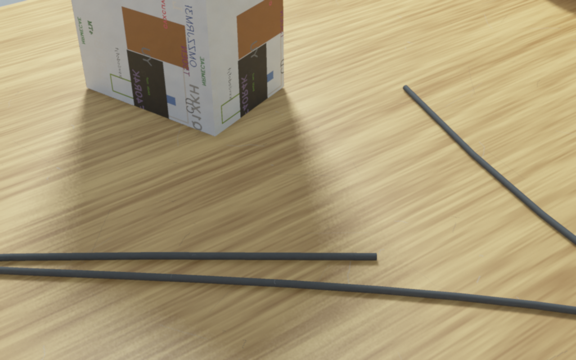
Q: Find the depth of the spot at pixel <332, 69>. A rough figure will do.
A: 0.45 m, roughly.
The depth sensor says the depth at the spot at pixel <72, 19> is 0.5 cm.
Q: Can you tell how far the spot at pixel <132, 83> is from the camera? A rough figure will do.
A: 0.41 m, roughly.
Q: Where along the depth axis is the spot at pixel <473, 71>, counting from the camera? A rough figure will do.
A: The spot at pixel <473, 71> sits about 0.44 m away.
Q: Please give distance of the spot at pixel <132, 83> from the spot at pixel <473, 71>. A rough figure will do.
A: Close to 0.19 m.
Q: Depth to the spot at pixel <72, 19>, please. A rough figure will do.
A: That 0.5 cm doesn't fit this picture. I'd estimate 0.5 m.
